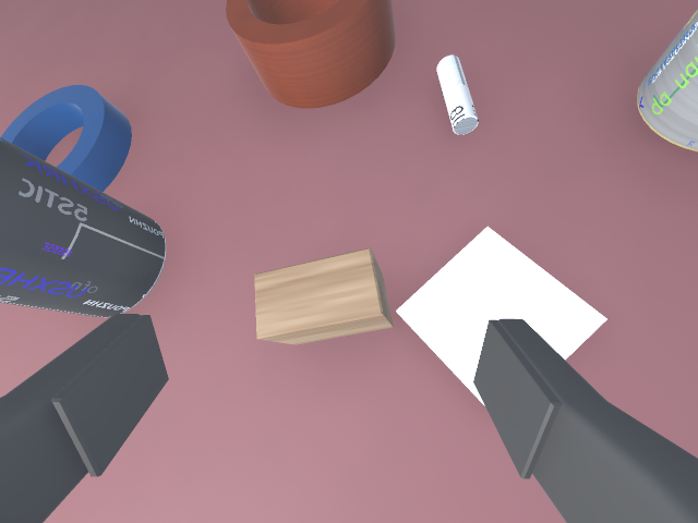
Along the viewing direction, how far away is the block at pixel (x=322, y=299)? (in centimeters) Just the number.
13
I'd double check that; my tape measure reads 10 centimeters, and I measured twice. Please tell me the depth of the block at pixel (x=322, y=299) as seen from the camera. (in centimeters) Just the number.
10
